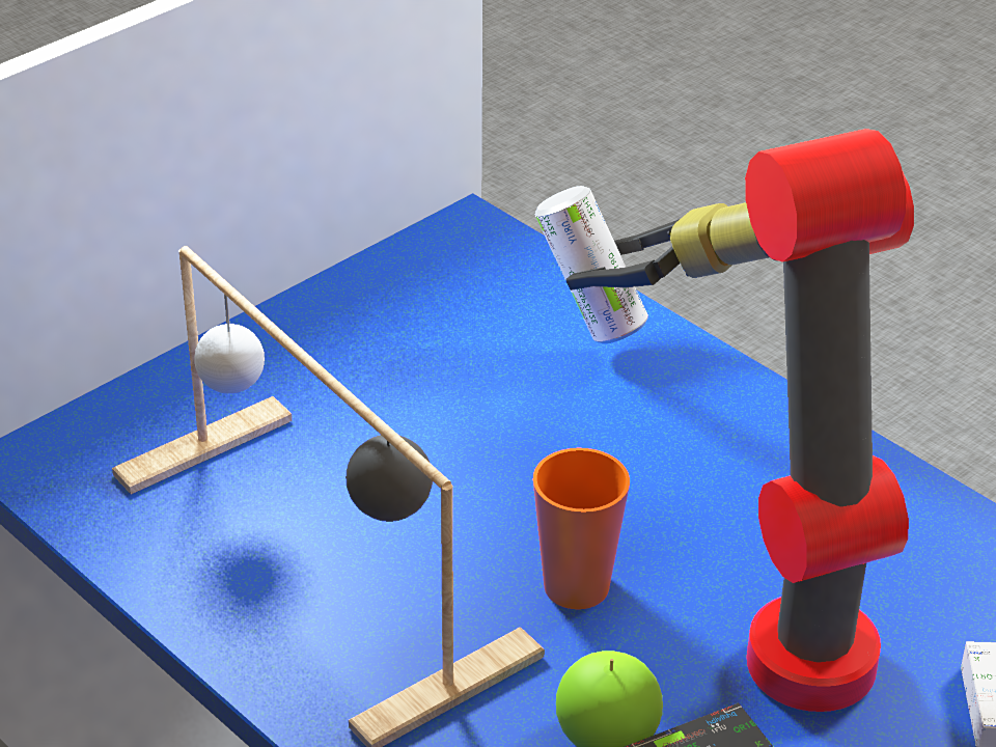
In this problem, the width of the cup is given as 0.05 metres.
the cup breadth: 0.05 metres
